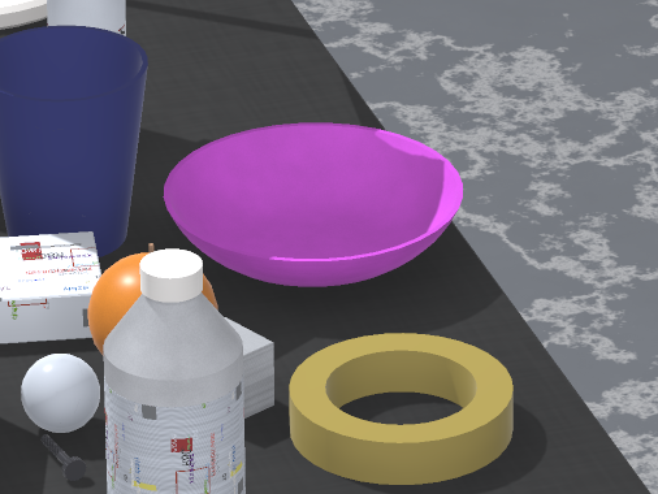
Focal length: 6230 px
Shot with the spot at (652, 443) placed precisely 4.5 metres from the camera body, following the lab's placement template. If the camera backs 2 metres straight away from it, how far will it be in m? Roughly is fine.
6.5 metres

